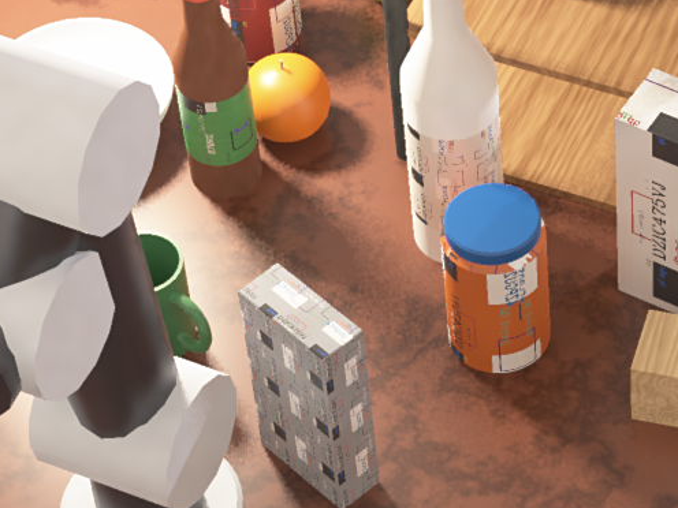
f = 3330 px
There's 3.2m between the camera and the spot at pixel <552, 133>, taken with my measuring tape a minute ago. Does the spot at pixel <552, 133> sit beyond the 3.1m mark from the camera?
yes
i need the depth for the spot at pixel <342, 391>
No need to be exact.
2.8m.
